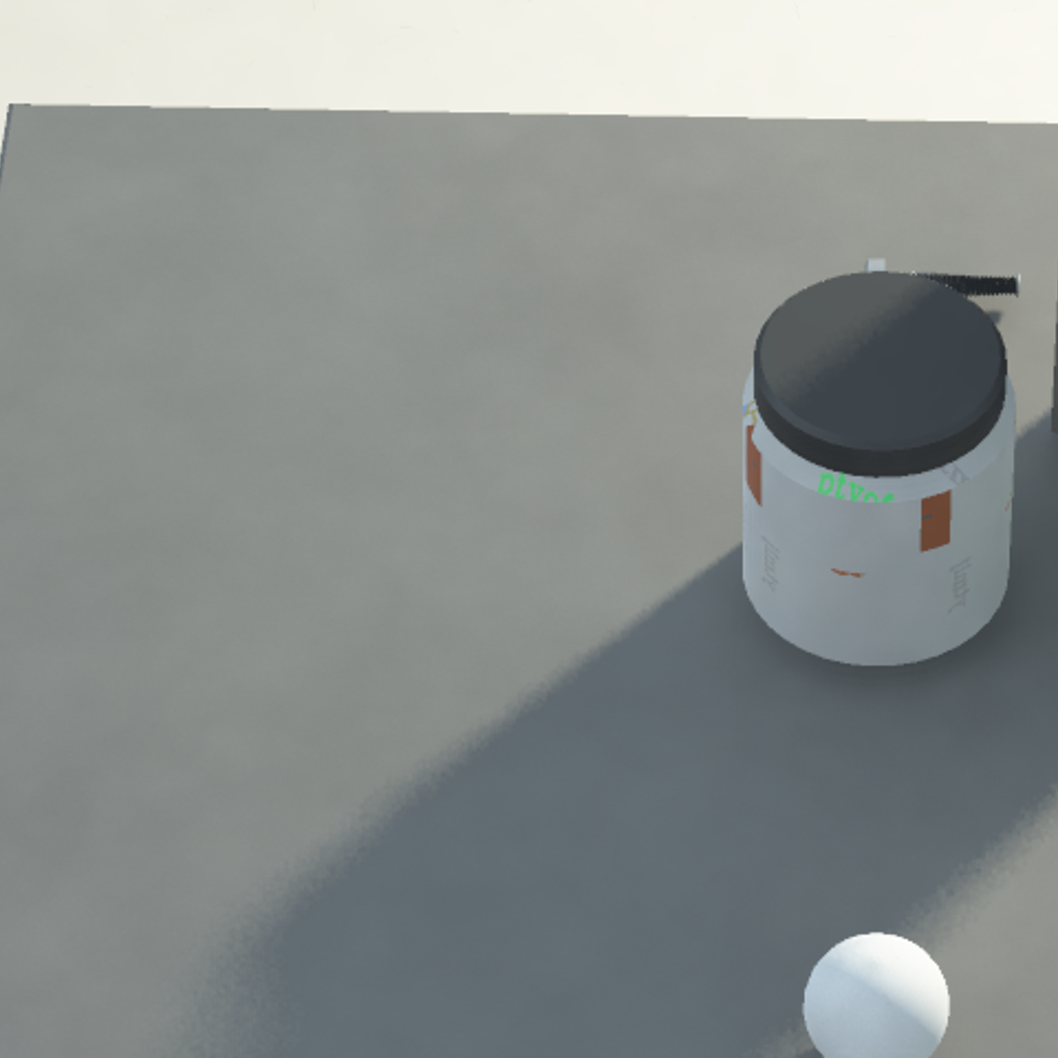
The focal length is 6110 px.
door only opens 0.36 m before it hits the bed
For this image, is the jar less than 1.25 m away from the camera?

no

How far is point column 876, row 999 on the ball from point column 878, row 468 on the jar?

0.16 m or so.

